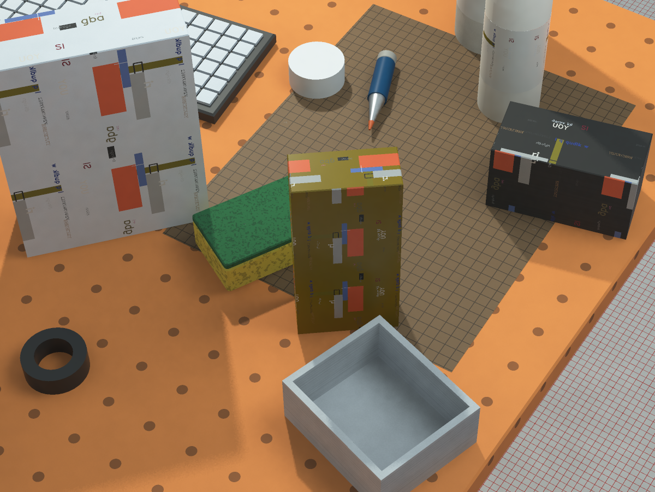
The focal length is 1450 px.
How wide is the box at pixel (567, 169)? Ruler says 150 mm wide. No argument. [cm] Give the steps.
Actual span = 15.0 cm (your figure)
No estimate is needed, so the answer is 15.0 cm.
